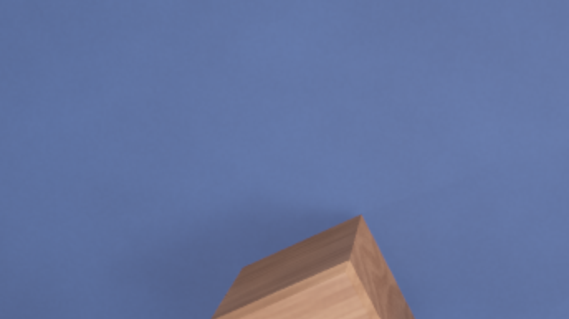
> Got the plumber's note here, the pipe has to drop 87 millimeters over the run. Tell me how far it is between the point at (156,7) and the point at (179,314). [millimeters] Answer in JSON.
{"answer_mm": 59}
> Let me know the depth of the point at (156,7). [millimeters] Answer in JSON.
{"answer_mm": 136}
